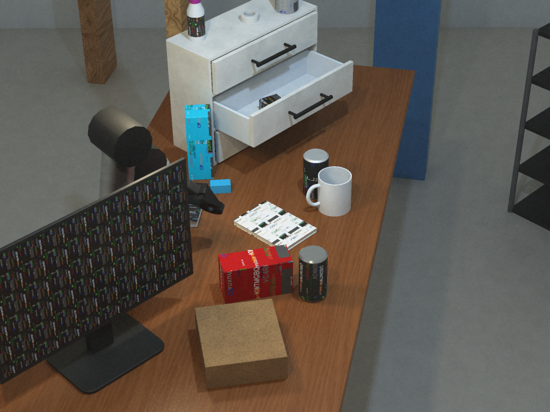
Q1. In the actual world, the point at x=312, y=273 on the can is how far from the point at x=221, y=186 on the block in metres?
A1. 0.51

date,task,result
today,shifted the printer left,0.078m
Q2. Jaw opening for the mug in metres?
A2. 0.11

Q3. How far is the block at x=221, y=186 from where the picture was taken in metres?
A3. 2.88

